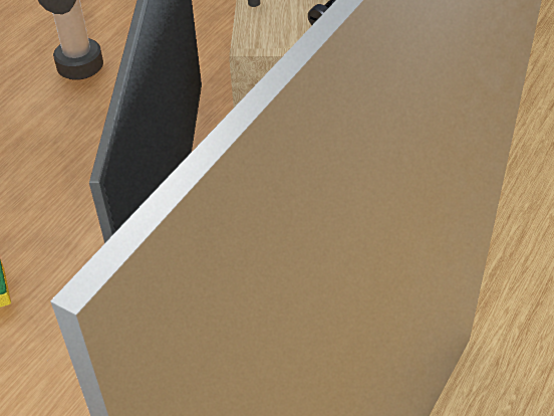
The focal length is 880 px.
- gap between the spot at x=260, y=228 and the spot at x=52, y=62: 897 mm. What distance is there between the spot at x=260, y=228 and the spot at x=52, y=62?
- 897 mm.
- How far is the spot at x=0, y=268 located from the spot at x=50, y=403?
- Approx. 209 mm.
